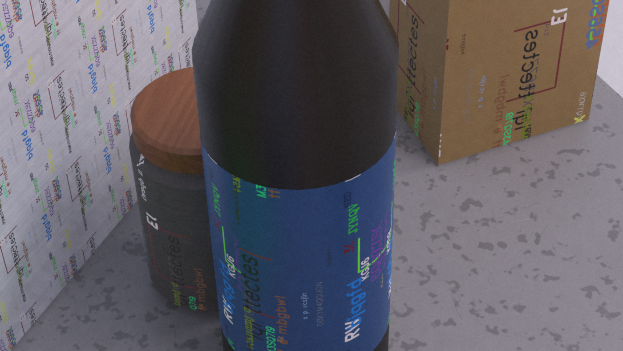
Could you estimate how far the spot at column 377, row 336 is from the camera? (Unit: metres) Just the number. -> 0.53
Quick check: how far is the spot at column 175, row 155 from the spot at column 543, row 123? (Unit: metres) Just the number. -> 0.246
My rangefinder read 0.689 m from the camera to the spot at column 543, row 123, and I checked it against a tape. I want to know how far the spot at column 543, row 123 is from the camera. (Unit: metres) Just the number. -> 0.689
